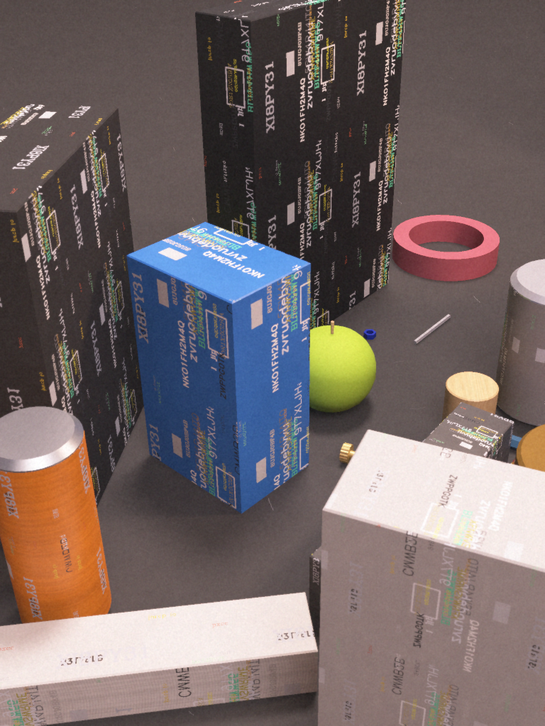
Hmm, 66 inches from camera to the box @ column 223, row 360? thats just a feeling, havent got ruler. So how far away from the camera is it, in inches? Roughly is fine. 21
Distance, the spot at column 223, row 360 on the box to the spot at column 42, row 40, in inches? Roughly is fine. 57
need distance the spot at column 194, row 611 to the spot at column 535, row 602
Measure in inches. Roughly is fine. 9
